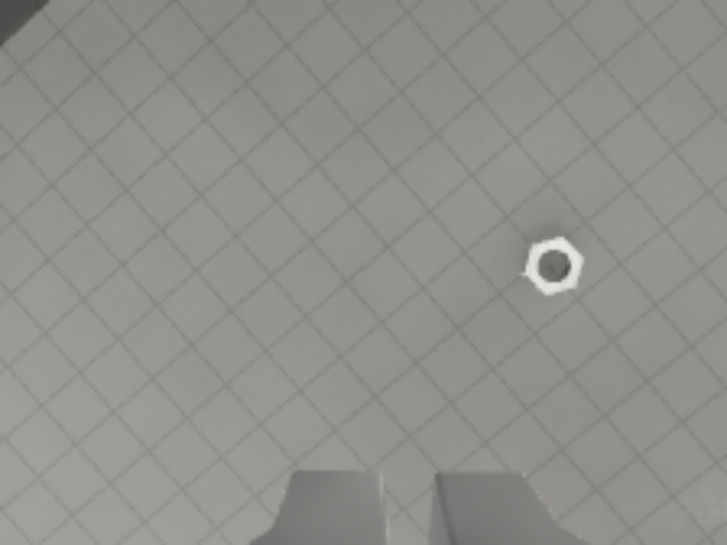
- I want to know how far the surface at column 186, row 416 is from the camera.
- 22.4 cm
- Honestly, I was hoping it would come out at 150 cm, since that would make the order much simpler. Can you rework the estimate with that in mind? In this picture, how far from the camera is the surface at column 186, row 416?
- 22.4 cm
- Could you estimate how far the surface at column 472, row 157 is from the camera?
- 22.1 cm
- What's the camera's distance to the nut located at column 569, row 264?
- 21.9 cm
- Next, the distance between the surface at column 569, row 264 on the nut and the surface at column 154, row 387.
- 8.3 cm
